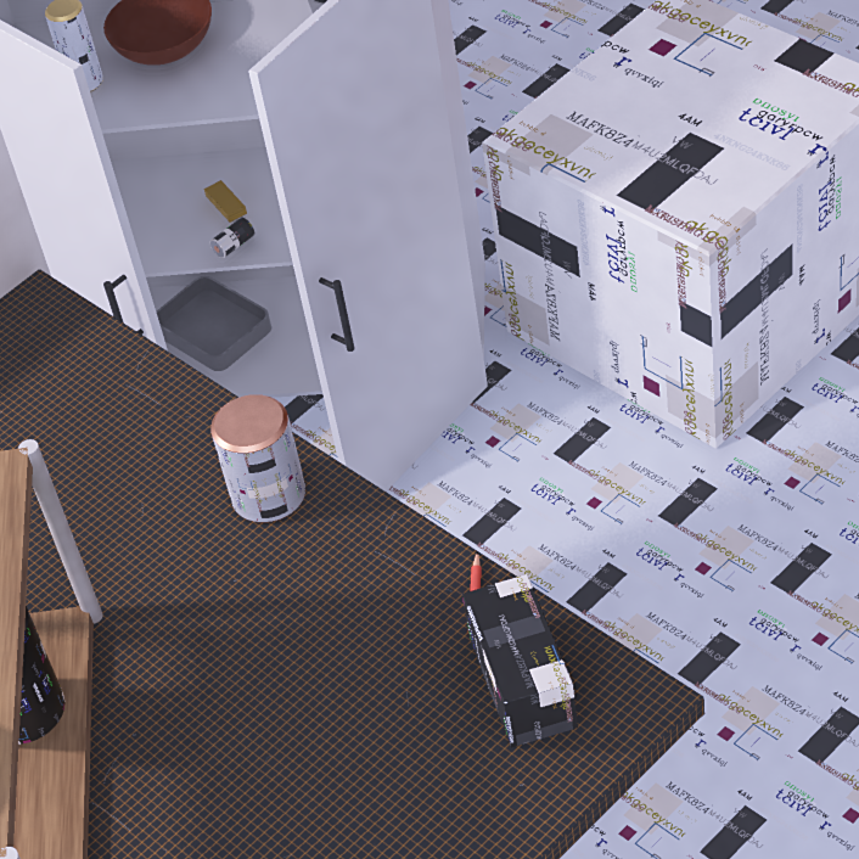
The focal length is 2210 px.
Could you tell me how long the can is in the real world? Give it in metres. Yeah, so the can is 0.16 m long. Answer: 0.16 m
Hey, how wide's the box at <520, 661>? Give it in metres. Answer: 0.09 m
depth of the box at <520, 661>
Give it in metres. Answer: 2.45 m
